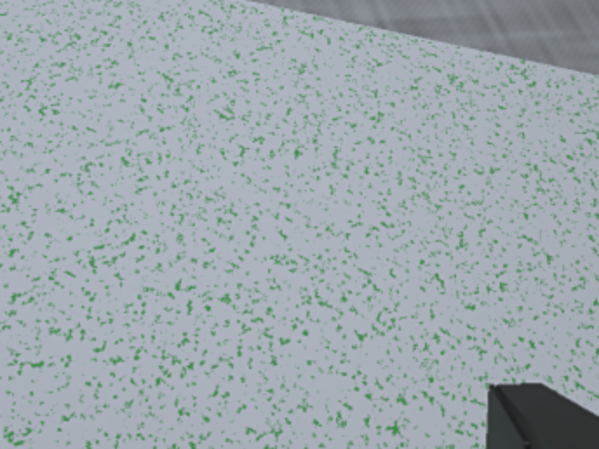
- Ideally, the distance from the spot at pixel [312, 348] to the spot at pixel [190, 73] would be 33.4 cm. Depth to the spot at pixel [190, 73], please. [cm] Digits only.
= 23.9
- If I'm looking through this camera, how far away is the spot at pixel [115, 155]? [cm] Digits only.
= 21.8
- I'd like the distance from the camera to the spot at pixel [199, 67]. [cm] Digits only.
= 24.1
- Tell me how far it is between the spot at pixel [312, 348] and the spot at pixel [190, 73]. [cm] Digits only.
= 9.1
